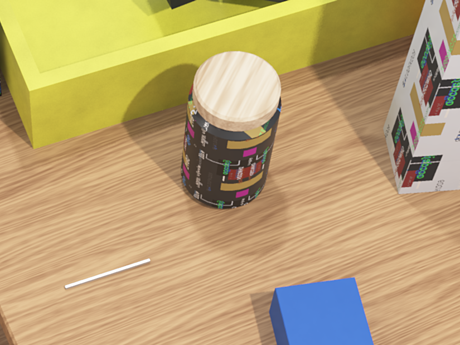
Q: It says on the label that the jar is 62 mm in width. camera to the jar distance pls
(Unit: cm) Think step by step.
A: Actual size ≈ 6.2 cm (from the question)
Opposite edges: (185, 121), (274, 138)
Size in pixels = √((274 − 185)² + (138 − 121)²) = 91 px
Focal length ≈ 1330 px
Distance from the camera = focal length × actual size / size in pixels = 1330 × 6.2 / 91 = 90.6 cm
